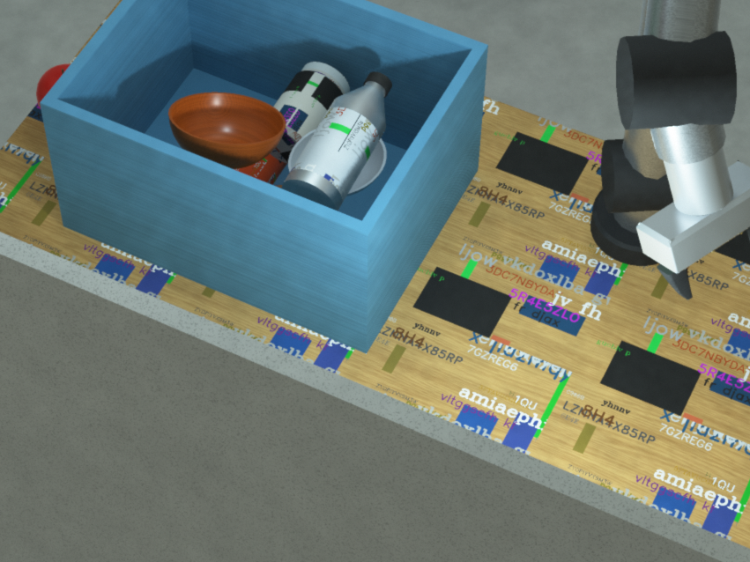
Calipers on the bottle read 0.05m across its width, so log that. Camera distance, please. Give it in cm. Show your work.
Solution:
Real size = 5.0 cm, as given
Opposite edges: (319, 123), (370, 154)
Apparent size = √((370 − 319)² + (154 − 123)²) = 60 px
Focal length ≈ 1960 px
Distance = focal length × real size ÷ apparent size = 1960 × 5.0 ÷ 60 = 163.3 cm
